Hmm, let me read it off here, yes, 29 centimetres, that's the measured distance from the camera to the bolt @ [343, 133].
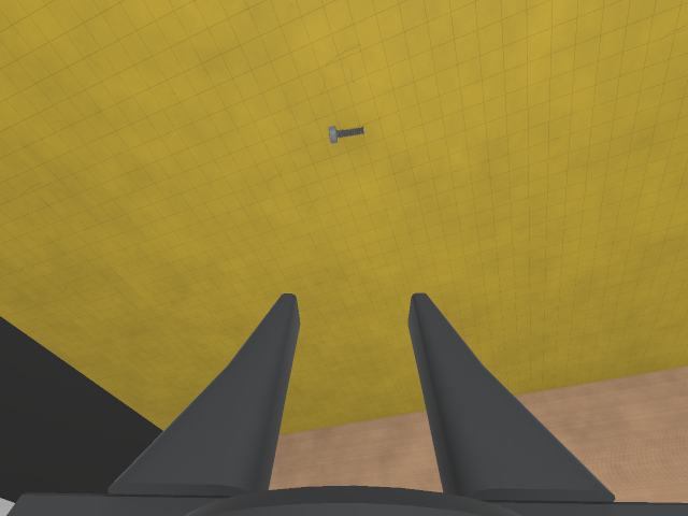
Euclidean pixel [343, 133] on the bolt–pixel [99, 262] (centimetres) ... 36
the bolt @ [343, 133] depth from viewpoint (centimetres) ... 29
